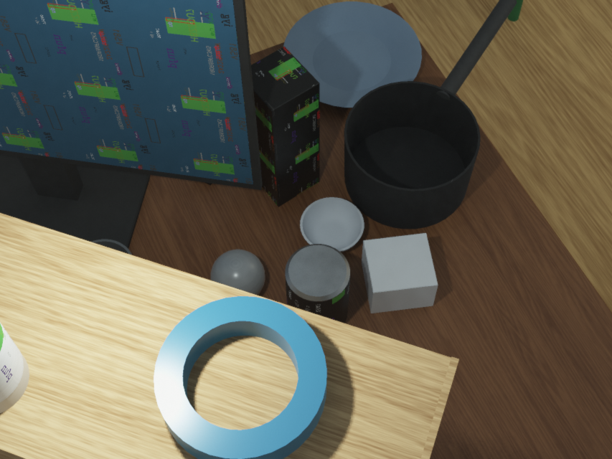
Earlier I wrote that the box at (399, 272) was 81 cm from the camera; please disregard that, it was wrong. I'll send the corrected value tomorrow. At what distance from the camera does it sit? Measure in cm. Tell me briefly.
Looks like 111.7 cm.
